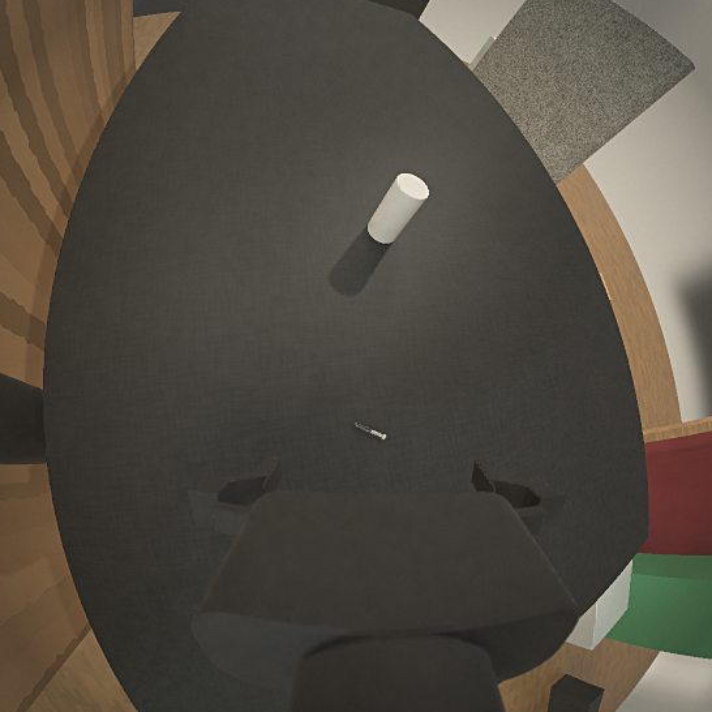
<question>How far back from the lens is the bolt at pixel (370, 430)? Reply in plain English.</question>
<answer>Somewhere near 23.2cm.</answer>
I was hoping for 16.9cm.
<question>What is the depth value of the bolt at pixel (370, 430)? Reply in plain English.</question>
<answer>Estimated at 23.2cm.</answer>
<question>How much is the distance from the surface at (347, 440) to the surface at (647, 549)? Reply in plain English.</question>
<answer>About 180.1cm, straight-line.</answer>
